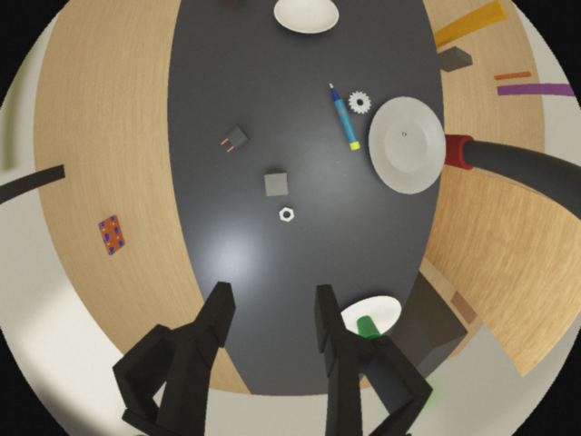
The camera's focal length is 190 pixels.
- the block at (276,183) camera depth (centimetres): 32.9
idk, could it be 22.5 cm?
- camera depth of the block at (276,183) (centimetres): 32.9
